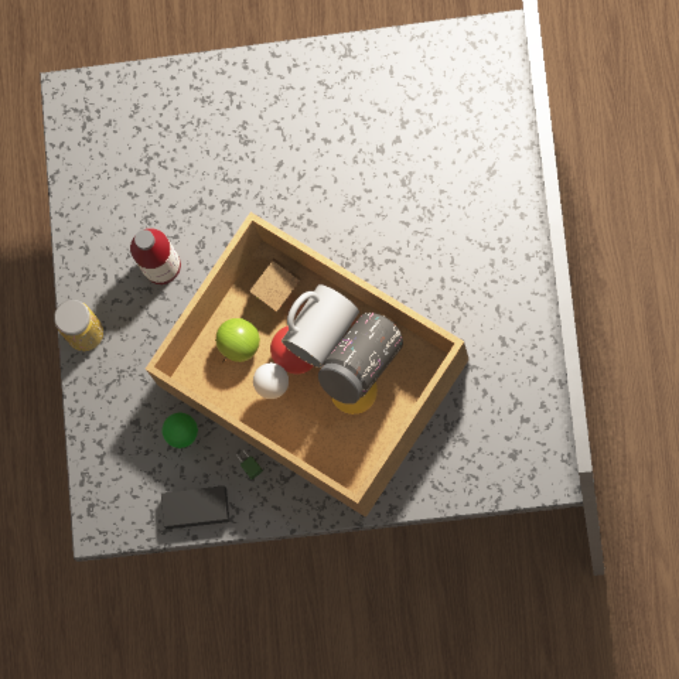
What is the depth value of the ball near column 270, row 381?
roughly 14.2 feet
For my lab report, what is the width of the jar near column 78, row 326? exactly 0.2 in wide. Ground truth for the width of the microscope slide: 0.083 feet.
That 0.2 in doesn't fit this picture. I'd estimate 0.2 feet.
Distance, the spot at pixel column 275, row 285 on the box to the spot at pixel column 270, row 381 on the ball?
roughly 0.5 feet
